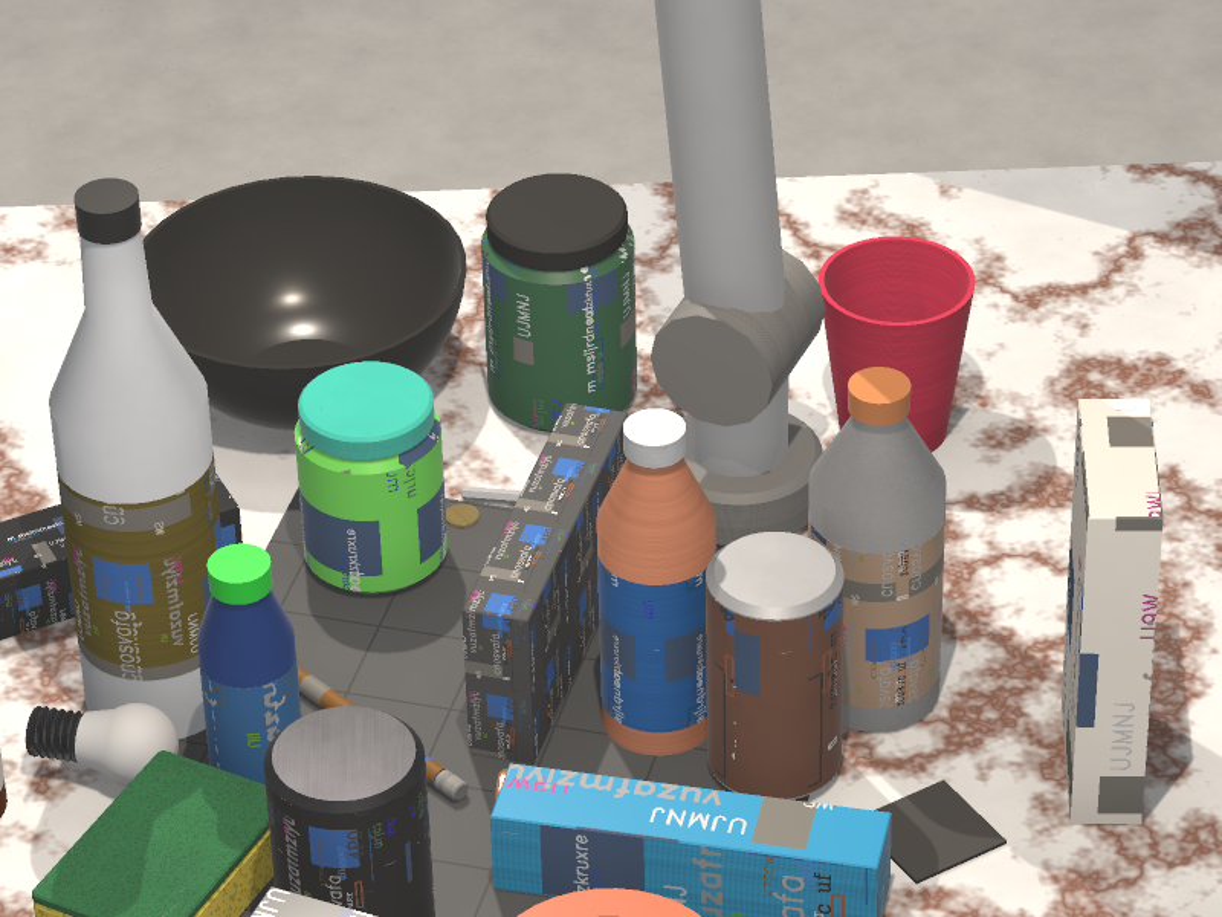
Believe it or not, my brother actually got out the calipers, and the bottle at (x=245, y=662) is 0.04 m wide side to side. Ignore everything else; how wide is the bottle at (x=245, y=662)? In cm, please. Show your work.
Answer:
Real span = 4.0 cm (your figure)
No estimate is needed, so the answer is 4.0 cm.
